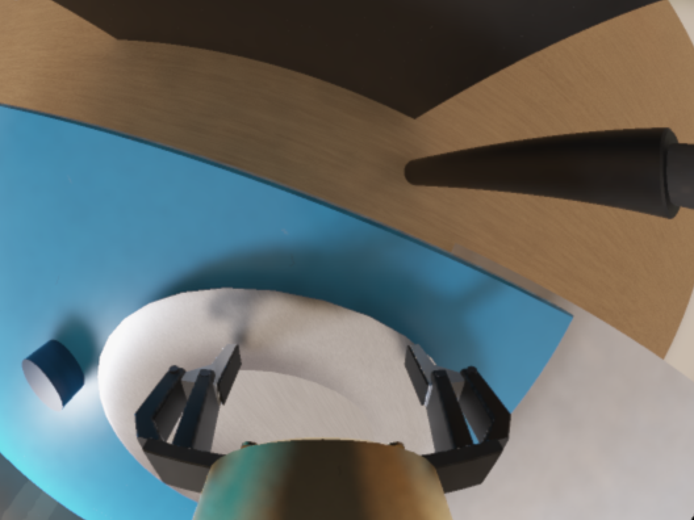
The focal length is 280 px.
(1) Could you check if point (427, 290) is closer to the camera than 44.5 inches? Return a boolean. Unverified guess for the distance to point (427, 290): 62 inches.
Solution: true
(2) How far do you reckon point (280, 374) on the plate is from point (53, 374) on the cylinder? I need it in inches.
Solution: 6.8 inches
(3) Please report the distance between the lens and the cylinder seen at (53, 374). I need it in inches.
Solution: 4.2 inches
